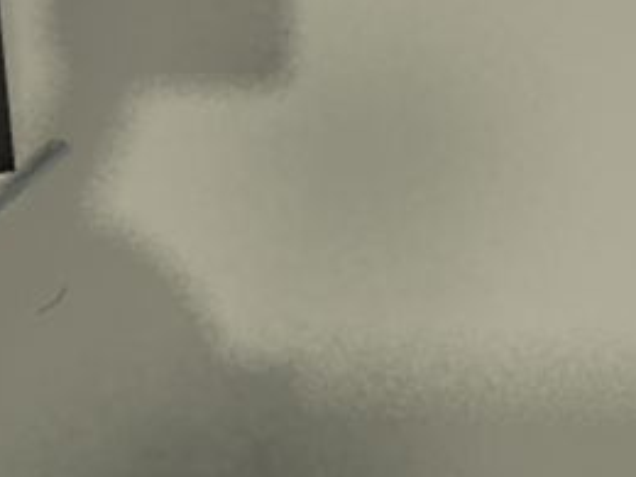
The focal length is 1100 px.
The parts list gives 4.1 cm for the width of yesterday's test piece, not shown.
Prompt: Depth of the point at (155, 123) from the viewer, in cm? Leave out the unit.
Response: 22.6

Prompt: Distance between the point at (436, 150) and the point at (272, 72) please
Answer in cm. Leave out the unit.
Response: 3.8

